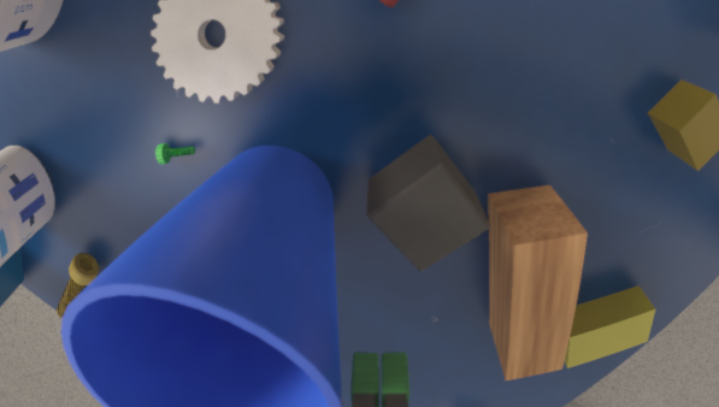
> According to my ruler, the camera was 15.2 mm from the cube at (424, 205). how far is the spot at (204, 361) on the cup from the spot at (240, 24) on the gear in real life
Around 13.2 centimetres.
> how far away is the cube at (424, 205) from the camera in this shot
About 15.2 centimetres, going by the photo. Is 15.2 mm a typo?
